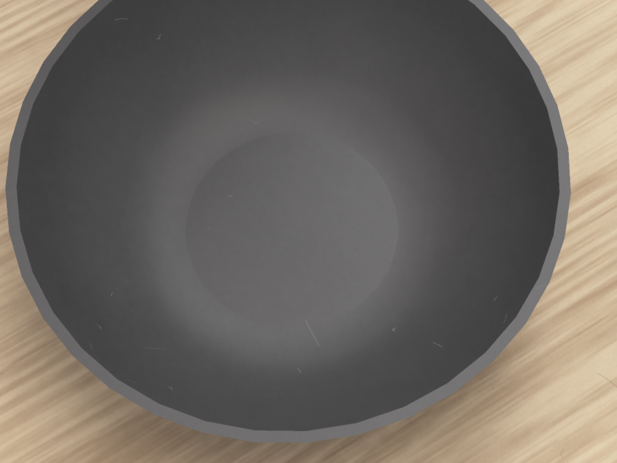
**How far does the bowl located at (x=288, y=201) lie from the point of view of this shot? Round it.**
approx. 44 cm

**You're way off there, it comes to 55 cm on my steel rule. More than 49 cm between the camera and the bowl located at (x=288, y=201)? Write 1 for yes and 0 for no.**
1

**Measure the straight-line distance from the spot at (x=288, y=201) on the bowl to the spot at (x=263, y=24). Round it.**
approx. 7 cm

